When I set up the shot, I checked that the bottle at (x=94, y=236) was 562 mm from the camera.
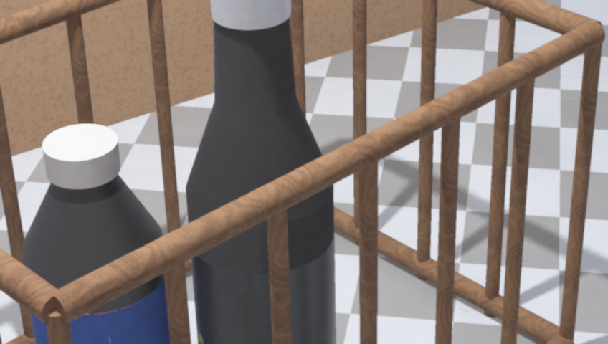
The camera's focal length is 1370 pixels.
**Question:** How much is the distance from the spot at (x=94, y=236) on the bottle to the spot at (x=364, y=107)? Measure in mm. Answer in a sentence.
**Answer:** Measured in 3D, the distance from the spot at (x=94, y=236) on the bottle to the spot at (x=364, y=107) is 221 mm.

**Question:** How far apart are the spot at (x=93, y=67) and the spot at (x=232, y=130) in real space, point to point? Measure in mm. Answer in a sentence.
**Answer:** The vector from the spot at (x=93, y=67) to the spot at (x=232, y=130) has a length of 368 mm.

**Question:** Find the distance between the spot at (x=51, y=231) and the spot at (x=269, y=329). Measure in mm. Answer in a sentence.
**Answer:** The straight-line distance between the spot at (x=51, y=231) and the spot at (x=269, y=329) is 99 mm.

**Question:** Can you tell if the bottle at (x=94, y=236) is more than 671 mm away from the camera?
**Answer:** no

